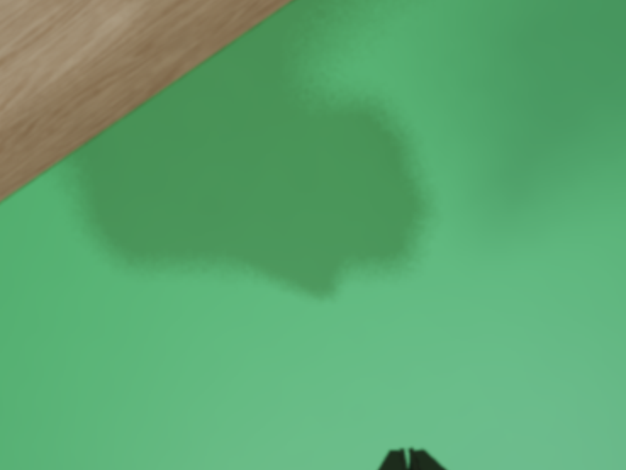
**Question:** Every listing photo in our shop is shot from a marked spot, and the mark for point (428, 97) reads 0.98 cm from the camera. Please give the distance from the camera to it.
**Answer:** It looks closer to 18.7 cm, so I'd double-check that 0.98 cm.

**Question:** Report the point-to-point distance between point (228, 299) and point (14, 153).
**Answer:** about 93.1 cm

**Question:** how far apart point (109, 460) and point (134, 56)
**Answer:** about 86.3 cm

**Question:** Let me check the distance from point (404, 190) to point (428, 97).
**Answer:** about 3.2 cm

